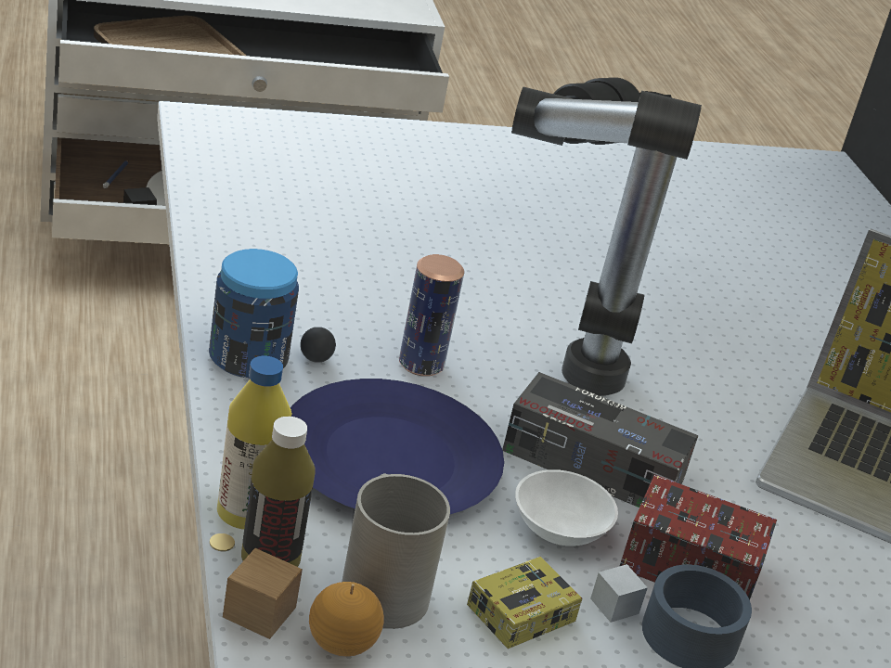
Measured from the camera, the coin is 1.45 m away.
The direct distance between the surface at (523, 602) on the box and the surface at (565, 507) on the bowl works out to 0.19 m.
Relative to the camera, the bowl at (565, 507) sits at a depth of 1.58 m.
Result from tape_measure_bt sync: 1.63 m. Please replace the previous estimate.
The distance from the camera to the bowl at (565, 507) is 1.63 m.
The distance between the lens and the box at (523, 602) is 1.45 m.
